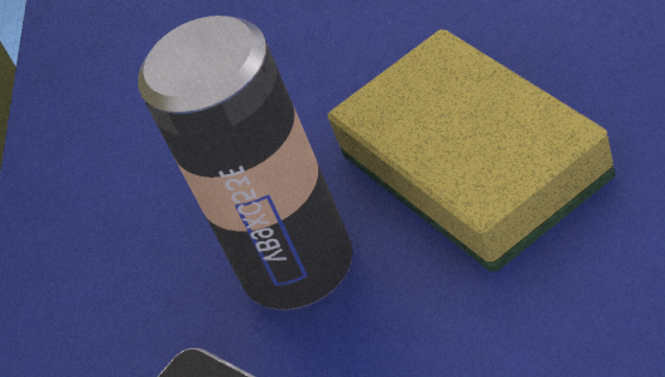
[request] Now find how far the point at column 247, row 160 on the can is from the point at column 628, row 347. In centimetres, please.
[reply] 16.7 cm
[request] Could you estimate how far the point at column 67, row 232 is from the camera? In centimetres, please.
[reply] 68 cm
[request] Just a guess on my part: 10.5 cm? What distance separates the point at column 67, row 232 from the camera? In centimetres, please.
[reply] 68 cm
